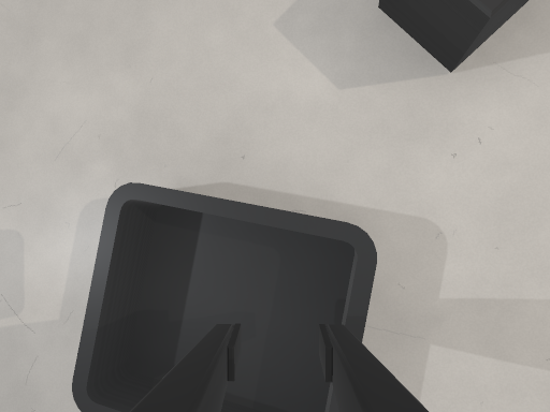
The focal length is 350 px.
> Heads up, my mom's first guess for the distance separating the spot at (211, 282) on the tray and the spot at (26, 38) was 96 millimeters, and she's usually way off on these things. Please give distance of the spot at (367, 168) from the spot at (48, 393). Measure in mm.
189 millimeters
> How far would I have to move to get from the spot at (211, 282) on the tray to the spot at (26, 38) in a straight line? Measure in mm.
163 millimeters
